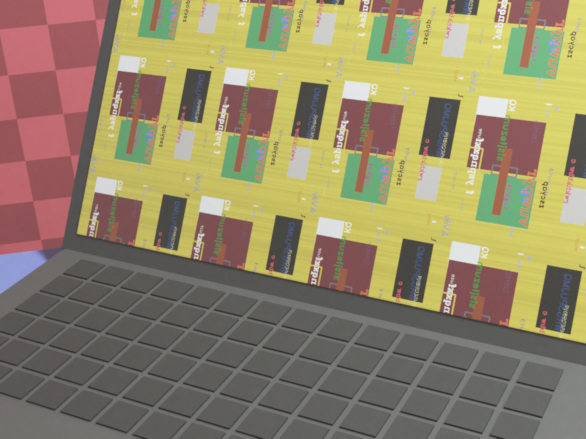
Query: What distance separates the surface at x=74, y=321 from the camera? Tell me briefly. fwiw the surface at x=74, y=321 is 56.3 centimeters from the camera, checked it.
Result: Depth: 56.3 centimeters.
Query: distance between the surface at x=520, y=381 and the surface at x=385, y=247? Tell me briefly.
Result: 10.7 centimeters
